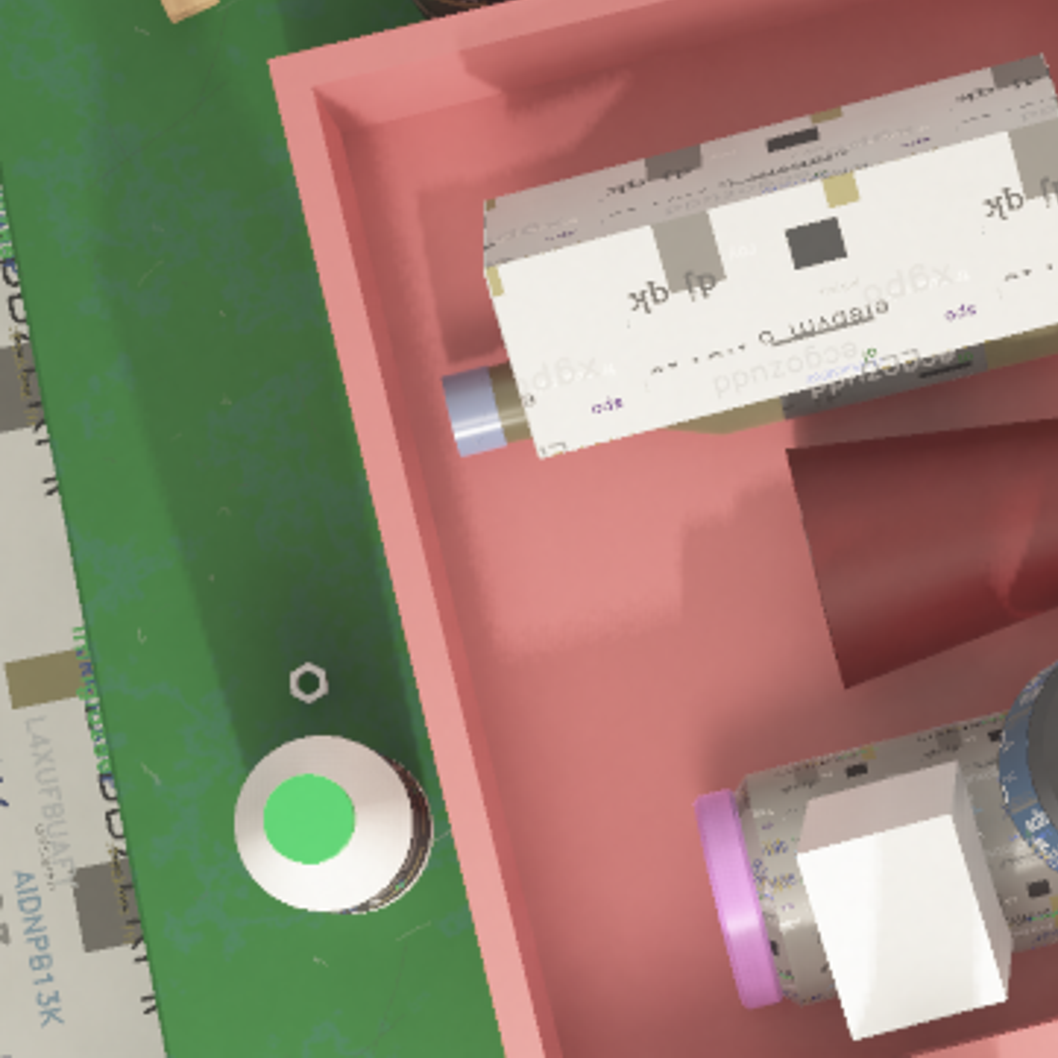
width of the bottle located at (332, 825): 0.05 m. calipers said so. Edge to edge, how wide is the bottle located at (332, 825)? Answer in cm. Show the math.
Actual size = 5.0 cm (as stated)
Answer: 5.0 cm
